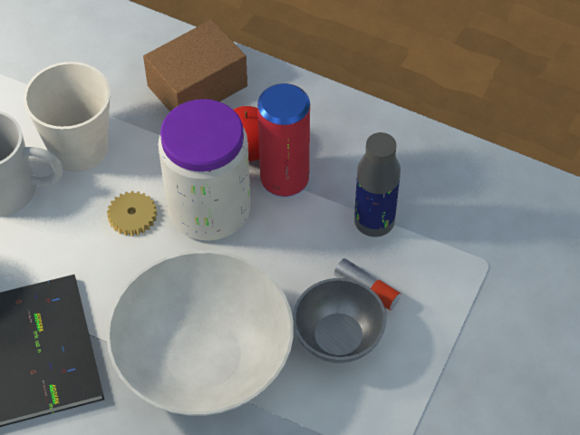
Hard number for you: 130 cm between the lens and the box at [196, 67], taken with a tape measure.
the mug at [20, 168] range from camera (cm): 122
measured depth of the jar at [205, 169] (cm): 115
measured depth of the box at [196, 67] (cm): 130
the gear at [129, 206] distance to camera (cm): 125
